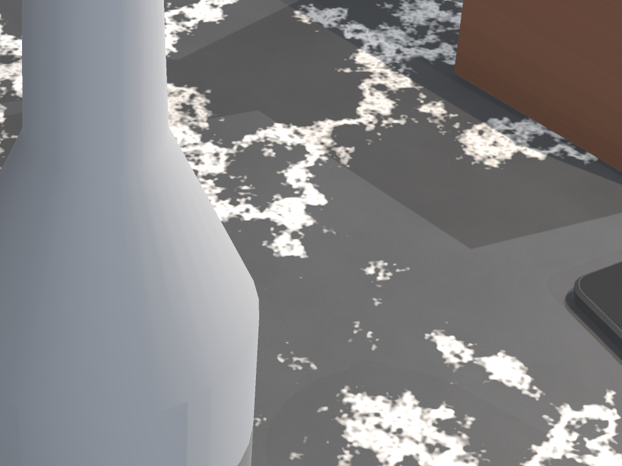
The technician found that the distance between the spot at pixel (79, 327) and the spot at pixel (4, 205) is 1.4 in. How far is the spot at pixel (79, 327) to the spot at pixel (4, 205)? 1.4 in.
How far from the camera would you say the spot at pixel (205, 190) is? 34.4 in.
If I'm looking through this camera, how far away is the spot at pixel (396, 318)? 32 in.
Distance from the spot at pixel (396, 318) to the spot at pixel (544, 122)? 6.5 in.
